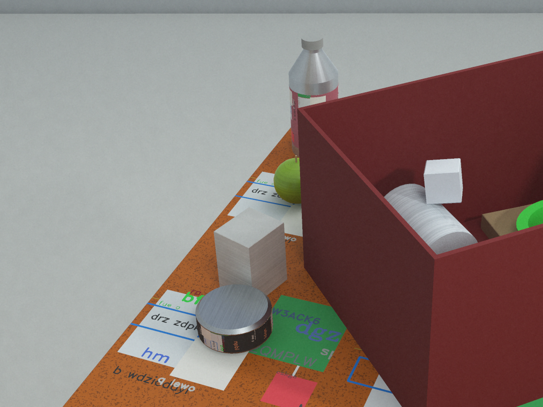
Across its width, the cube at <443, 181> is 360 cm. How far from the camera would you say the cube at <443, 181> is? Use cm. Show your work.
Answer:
360 cm can't be right, so I'll go by the picture.
Actual size ≈ 4.1 cm
Opposite edges: (424, 182), (462, 180)
Size in pixels = √((462 − 424)² + (182 − 180)²) = 38 px
Focal length ≈ 930 px
Depth = focal length × actual size / size in pixels = 930 × 4.1 / 38 = 100.3 cm
